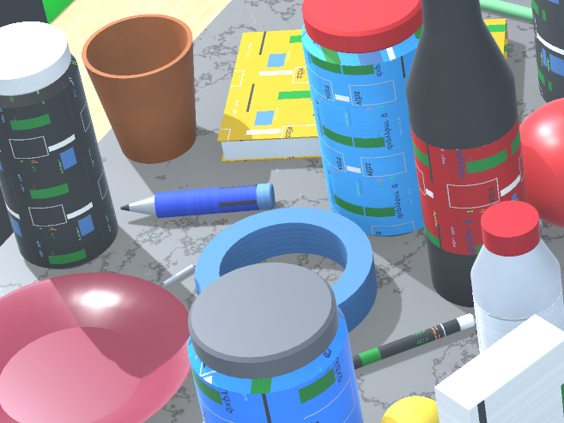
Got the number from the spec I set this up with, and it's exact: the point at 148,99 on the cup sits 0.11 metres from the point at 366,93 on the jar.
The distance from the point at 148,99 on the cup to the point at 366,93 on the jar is 0.11 metres.
